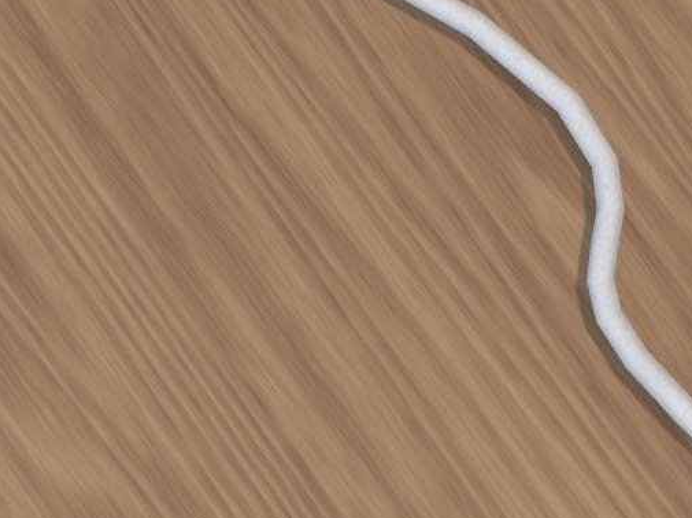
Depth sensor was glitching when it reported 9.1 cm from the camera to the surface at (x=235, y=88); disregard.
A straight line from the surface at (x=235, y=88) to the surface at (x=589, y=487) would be 8.4 cm long.
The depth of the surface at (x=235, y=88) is 69 cm.
